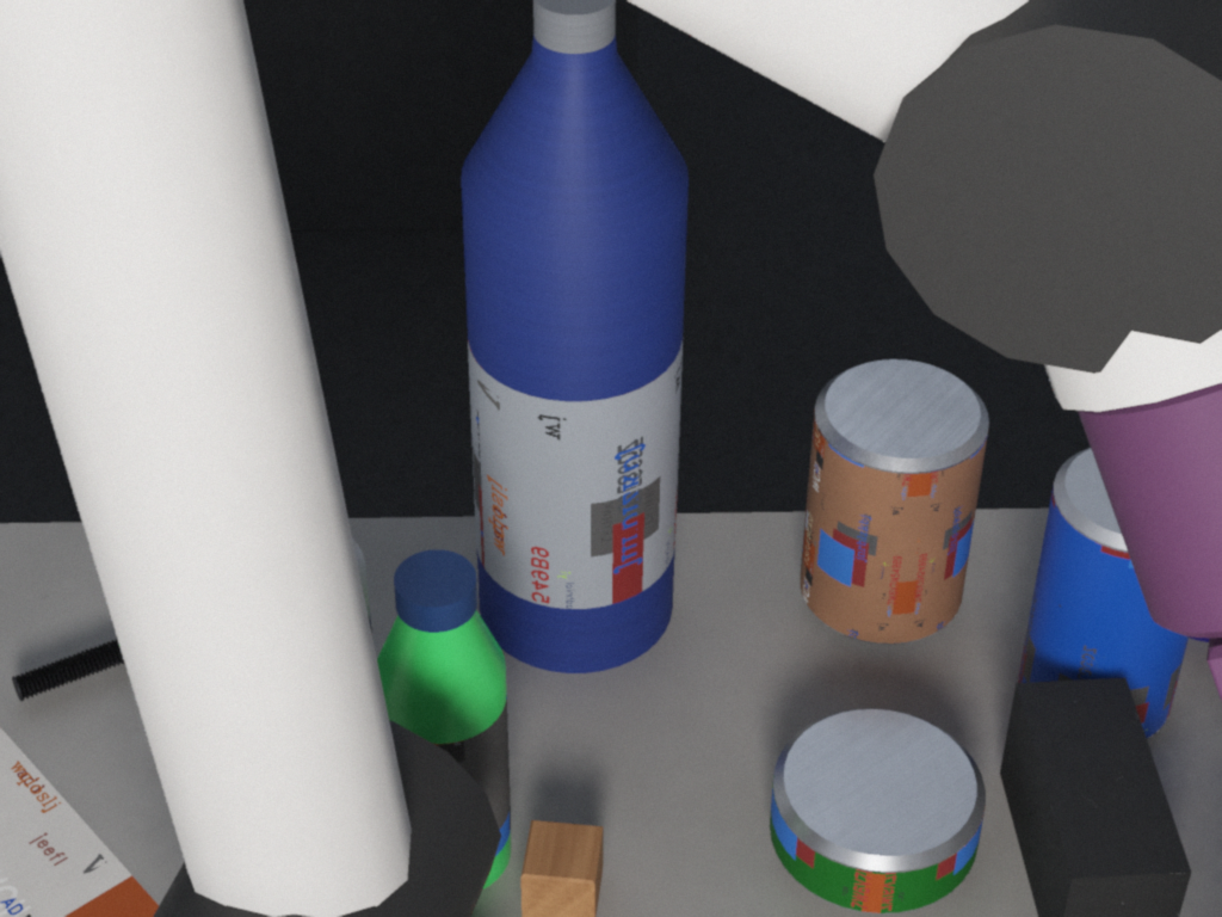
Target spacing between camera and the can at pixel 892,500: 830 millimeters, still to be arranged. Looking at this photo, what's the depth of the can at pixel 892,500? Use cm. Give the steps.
Real size ≈ 12.5 cm
Edges: (867, 641), (910, 361)
Size in the image = √((910 − 867)² + (641 − 361)²) = 283 px
Focal length ≈ 2260 px
Distance from the camera = focal length × real size ÷ size in the image = 2260 × 12.5 ÷ 283 = 99.8 cm
